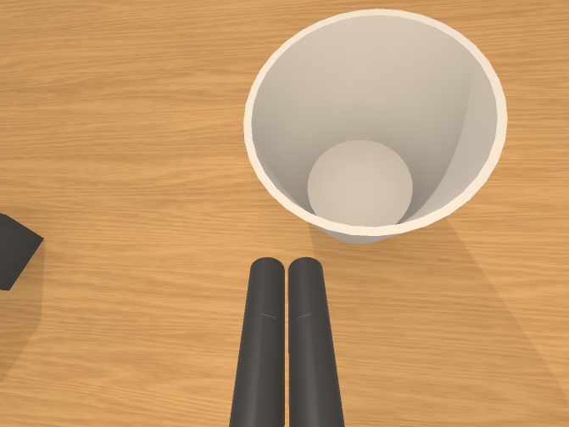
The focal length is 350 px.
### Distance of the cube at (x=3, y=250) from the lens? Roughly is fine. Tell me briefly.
The cube at (x=3, y=250) sits 20 centimeters from the camera.

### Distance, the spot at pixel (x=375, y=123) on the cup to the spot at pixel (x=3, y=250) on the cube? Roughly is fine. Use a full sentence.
Going straight from the spot at pixel (x=375, y=123) on the cup to the spot at pixel (x=3, y=250) on the cube covers 22 centimeters.

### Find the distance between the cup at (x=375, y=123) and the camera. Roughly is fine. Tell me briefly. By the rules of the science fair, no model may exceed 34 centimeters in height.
The depth of the cup at (x=375, y=123) is 19 centimeters.

